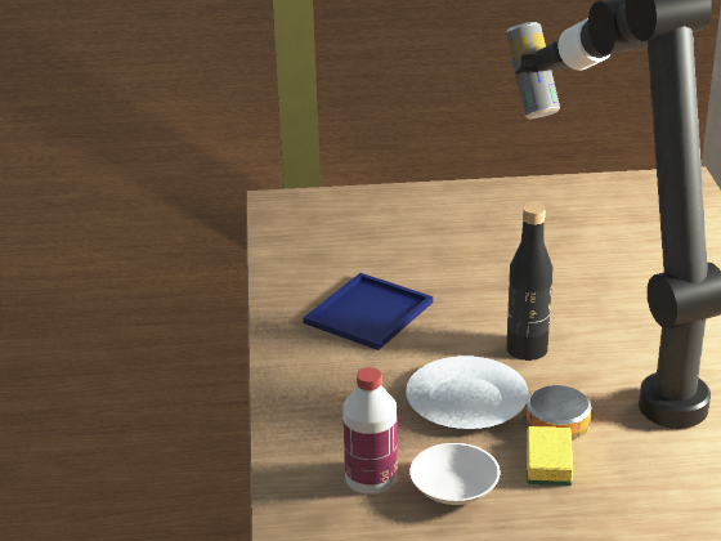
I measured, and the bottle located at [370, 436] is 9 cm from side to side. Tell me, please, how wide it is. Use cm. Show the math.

Real size ≈ 9.0 cm (from the question)
There's nothing to calculate: the width is 9.0 cm.
